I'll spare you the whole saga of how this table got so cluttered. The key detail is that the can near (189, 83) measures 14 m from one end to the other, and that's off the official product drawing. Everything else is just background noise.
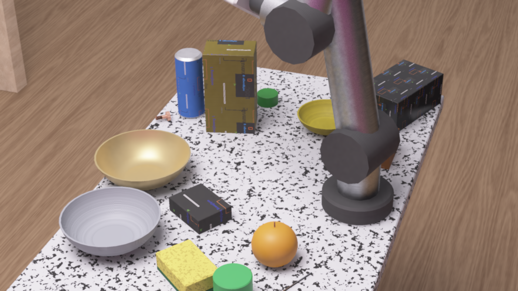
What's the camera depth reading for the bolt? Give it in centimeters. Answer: roughly 184 centimetres
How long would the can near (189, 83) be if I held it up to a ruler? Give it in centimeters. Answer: I think there's been a mix-up: it looks like 14 centimetres, not 14 m.
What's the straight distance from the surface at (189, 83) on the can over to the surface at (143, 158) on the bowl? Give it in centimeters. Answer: roughly 19 centimetres
